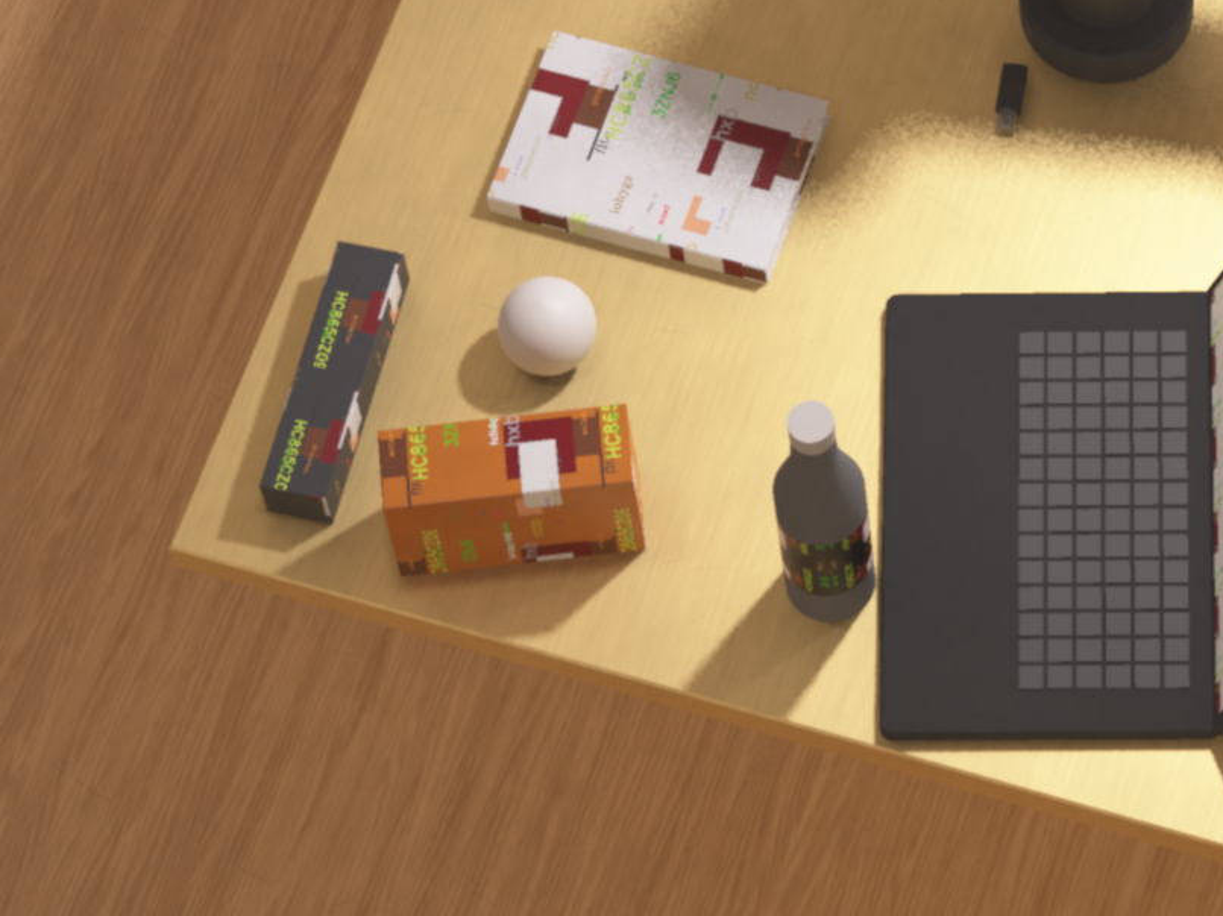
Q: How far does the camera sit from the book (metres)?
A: 4.18
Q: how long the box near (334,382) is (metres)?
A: 0.2
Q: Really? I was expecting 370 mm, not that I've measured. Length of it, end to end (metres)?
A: 0.2
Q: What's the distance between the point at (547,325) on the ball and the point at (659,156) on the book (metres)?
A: 0.17
